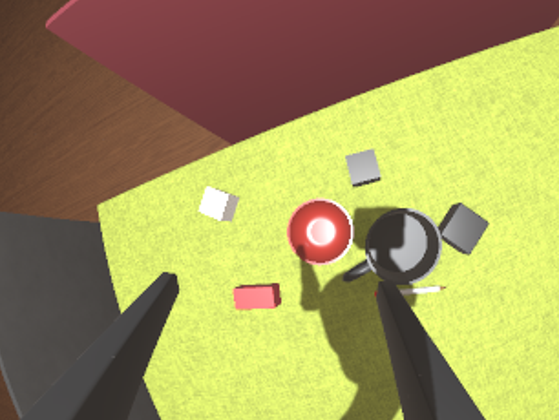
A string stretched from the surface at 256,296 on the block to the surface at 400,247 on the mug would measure 19.1 cm.
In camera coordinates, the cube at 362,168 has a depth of 37.2 cm.
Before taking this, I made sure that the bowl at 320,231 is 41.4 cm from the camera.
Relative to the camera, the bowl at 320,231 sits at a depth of 41.4 cm.
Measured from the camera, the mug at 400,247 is 38.4 cm away.
